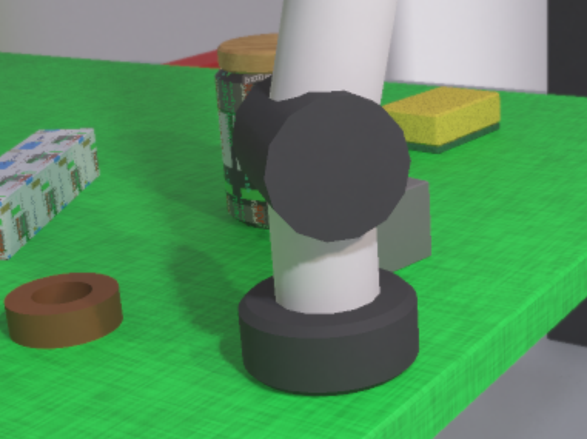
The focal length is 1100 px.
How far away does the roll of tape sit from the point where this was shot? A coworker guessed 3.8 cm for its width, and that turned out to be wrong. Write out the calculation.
Physical size ≈ 5.8 cm
Edges: (6, 320), (120, 301)
Apparent size = √((120 − 6)² + (320 − 301)²) = 116 px
Depth = focal length × physical size ÷ apparent size = 1100 × 5.8 ÷ 116 = 55.0 cm
